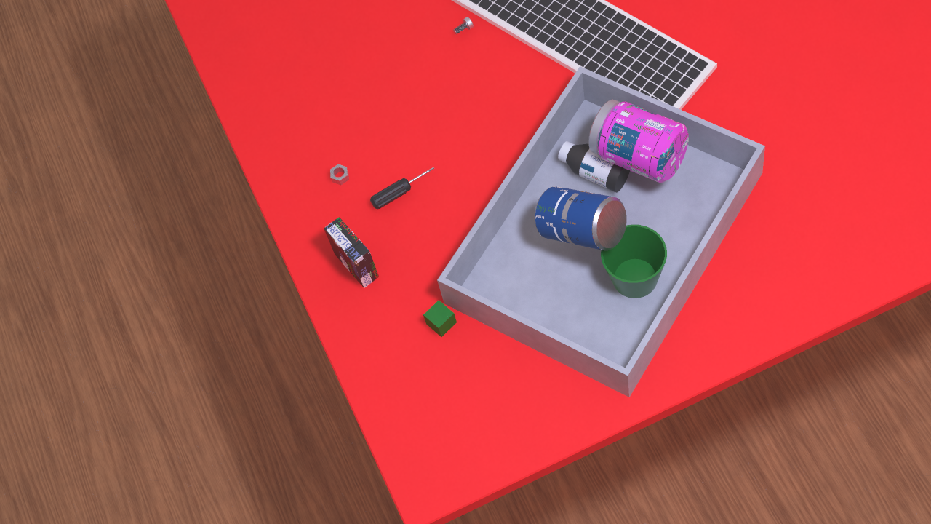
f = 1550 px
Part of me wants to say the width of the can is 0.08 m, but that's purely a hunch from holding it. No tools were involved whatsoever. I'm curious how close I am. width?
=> roughly 0.07 m
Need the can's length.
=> roughly 0.13 m
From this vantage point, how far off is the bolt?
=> roughly 2.41 m
